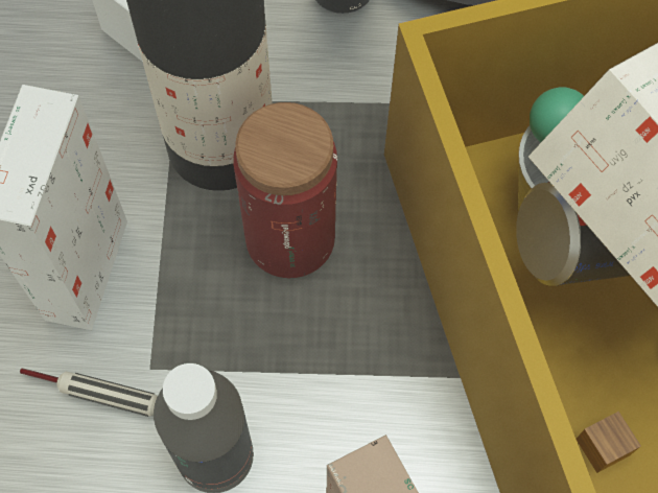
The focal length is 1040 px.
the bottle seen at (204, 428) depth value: 60.9 cm
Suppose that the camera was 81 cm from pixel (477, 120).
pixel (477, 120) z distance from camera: 81 cm
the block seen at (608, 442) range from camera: 71.4 cm
